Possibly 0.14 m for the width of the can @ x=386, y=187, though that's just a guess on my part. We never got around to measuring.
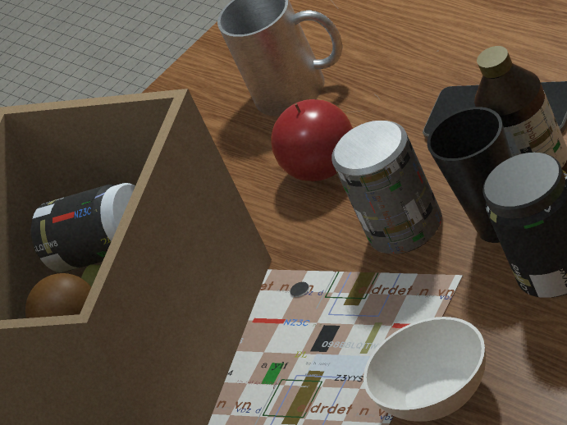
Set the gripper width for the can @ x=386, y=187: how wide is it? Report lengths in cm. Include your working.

Distance from the camera ~ 319.3 cm
Edge pixels: (351, 203), (423, 171)
Apparent span = sqrt((423 - 351)**2 + (203 - 171)**2) = 79 px
Focal length ~ 3440 px
Real span = distance from the camera * apparent span / focal length = 319.3 * 79 / 3440 = 7.3 cm
